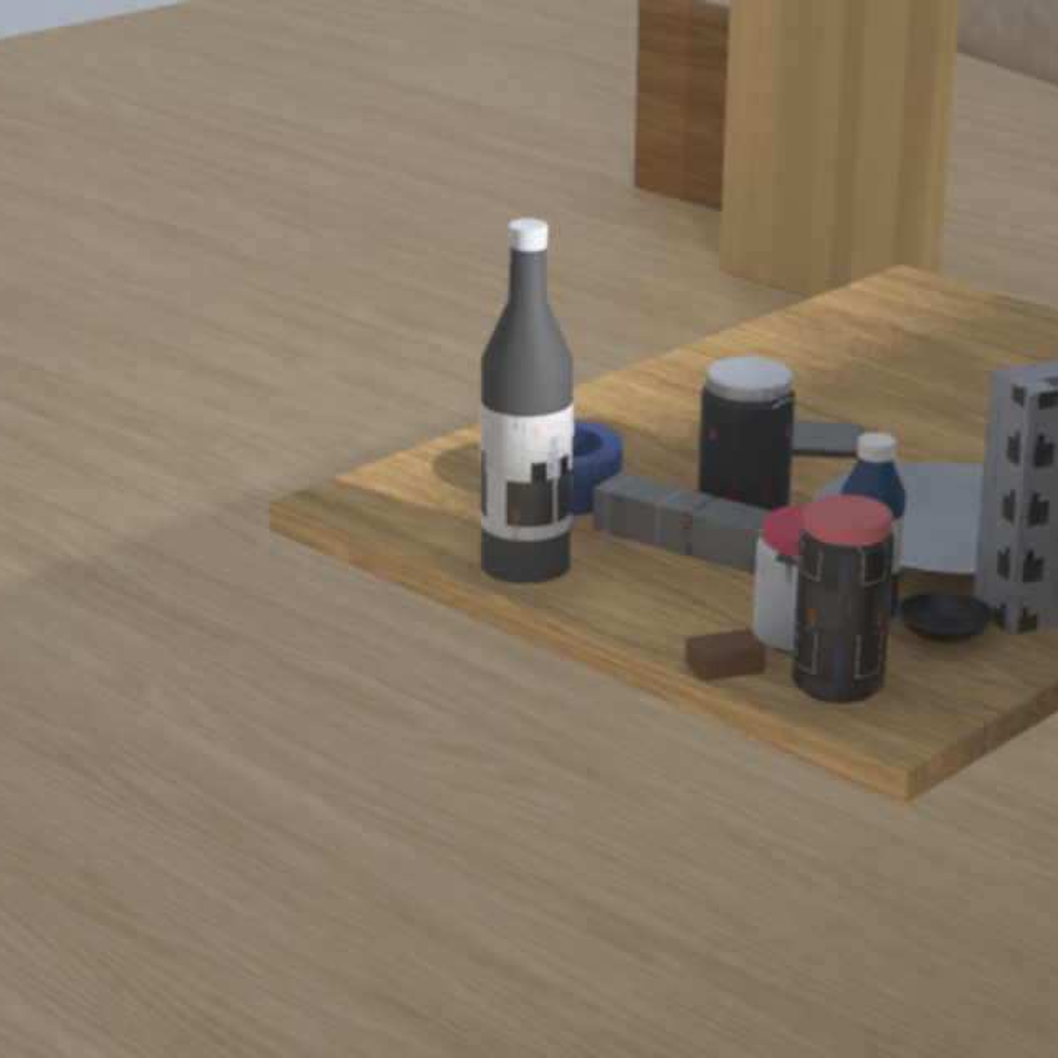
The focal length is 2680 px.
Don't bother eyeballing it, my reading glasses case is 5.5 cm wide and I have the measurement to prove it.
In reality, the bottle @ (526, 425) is 7 cm wide.
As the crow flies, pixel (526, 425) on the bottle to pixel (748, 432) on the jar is 24 cm.
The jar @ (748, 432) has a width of 8 cm.
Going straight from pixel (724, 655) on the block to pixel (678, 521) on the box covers 23 cm.
